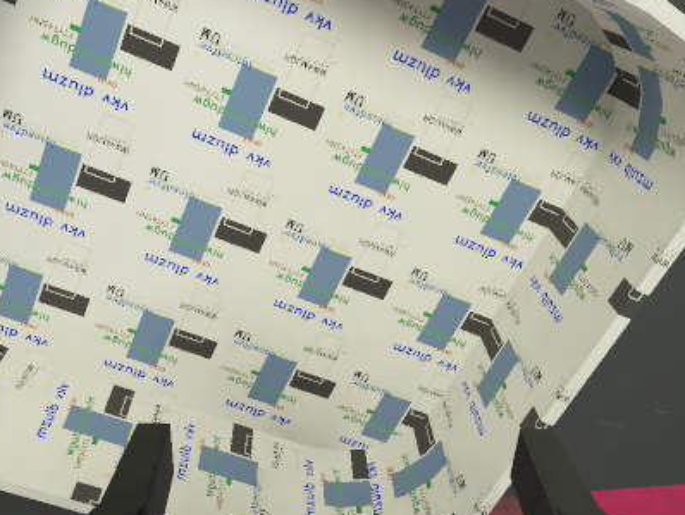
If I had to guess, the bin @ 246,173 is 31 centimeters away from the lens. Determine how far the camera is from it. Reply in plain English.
The bin @ 246,173 sits 27 centimeters from the camera.
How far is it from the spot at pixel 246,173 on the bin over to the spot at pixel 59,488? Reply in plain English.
A straight line from the spot at pixel 246,173 on the bin to the spot at pixel 59,488 would be 14.1 centimeters long.
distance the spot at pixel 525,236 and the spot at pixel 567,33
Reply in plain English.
The direct distance between the spot at pixel 525,236 and the spot at pixel 567,33 works out to 8.6 centimeters.
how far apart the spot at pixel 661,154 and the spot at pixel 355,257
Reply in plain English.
The distance from the spot at pixel 661,154 to the spot at pixel 355,257 is 12.5 centimeters.
